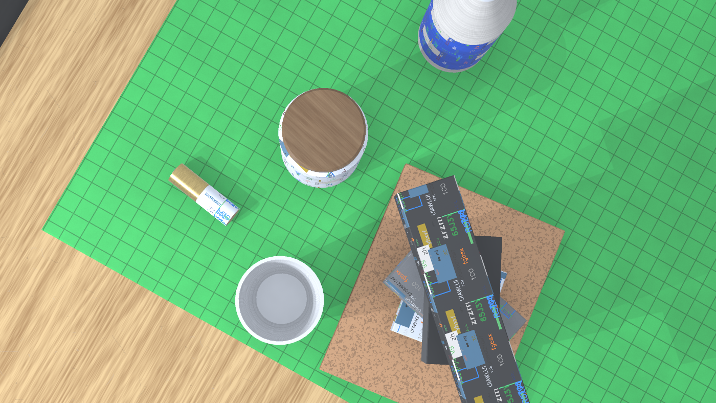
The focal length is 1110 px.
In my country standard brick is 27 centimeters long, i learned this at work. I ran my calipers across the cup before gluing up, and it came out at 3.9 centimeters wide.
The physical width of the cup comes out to 3.9 centimeters.
